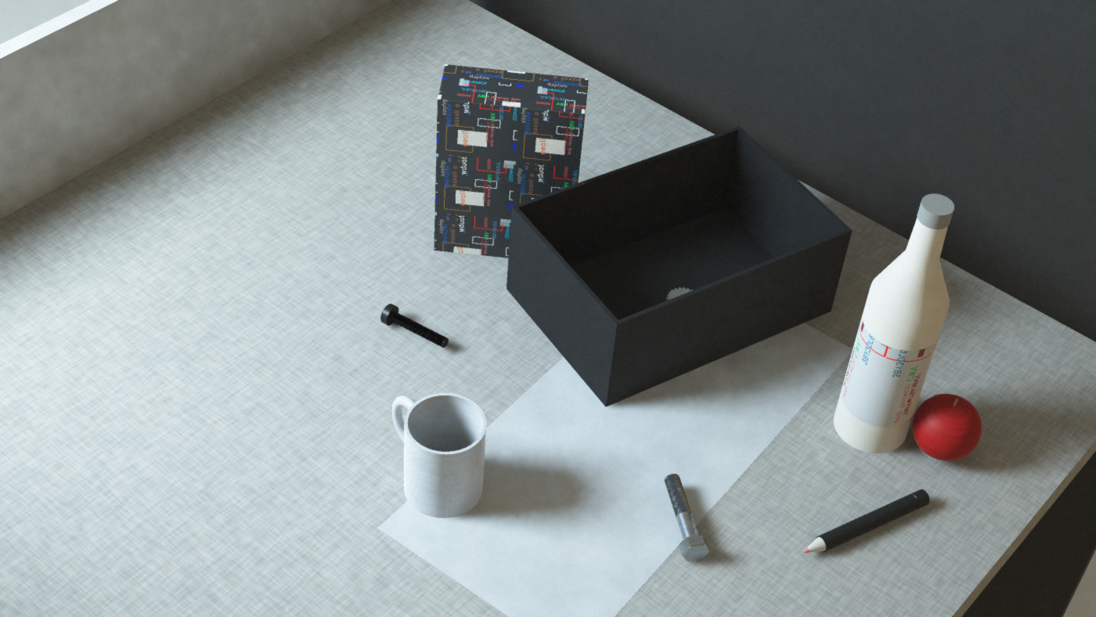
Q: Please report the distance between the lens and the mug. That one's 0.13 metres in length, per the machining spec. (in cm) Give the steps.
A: Physical size ≈ 13.0 cm (your figure)
Edge pixels: (439, 393), (439, 517)
Size in the image = 517 − 393 = 124 px
Focal length ≈ 1630 px
Distance from the camera = focal length × physical size / size in the image = 1630 × 13.0 / 124 = 170.9 cm
